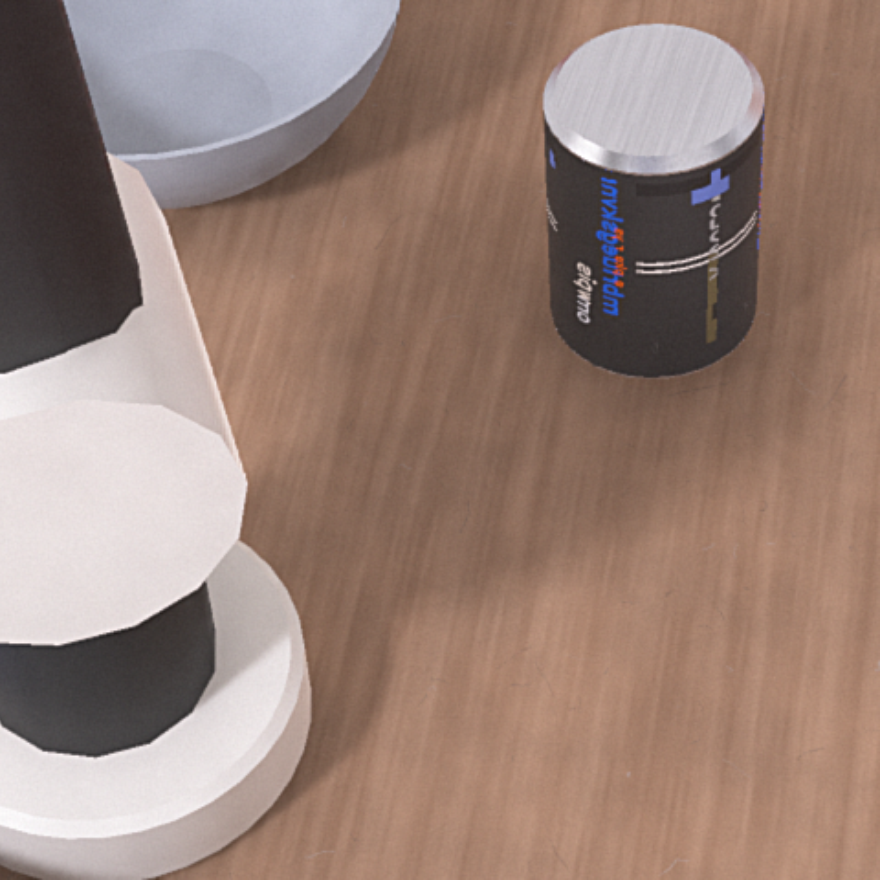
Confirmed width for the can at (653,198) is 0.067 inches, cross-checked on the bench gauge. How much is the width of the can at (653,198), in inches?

0.067 inches can't be right. It looks like about 2.8 inches.

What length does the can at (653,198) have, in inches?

Probably 5 inches.

